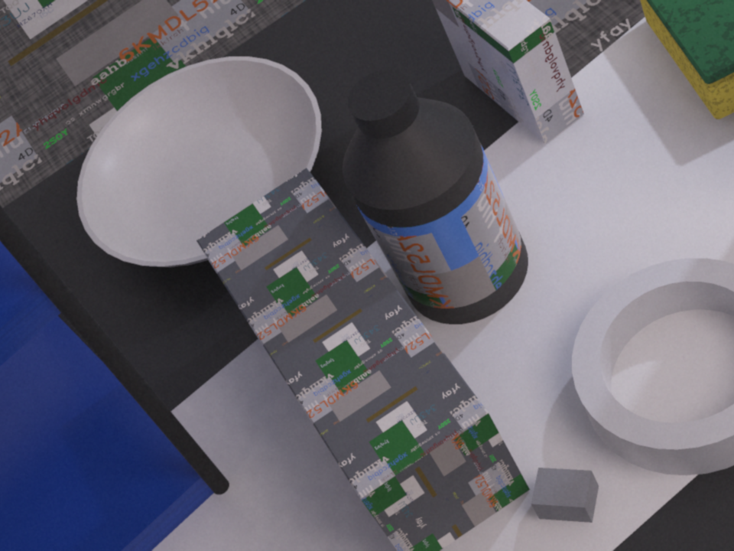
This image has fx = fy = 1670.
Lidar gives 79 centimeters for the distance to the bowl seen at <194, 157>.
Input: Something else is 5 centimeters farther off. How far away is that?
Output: 84 centimeters
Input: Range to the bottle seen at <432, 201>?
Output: roughly 62 centimeters
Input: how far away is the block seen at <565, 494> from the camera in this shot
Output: roughly 61 centimeters
